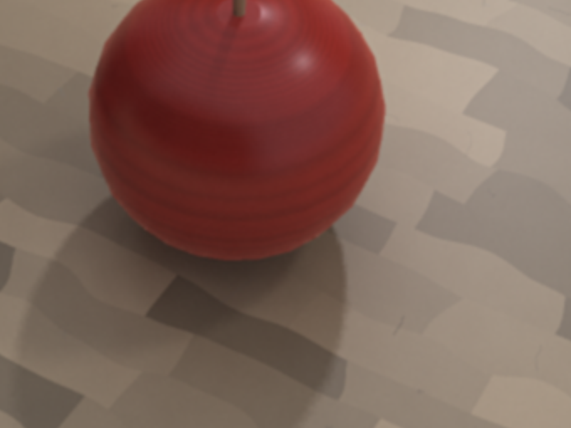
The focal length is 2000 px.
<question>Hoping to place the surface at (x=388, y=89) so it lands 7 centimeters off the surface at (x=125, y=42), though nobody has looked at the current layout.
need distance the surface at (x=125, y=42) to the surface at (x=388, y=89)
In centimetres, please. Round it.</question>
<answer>8 centimeters</answer>
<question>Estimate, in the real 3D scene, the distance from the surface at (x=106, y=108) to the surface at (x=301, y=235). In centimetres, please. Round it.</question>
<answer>5 centimeters</answer>
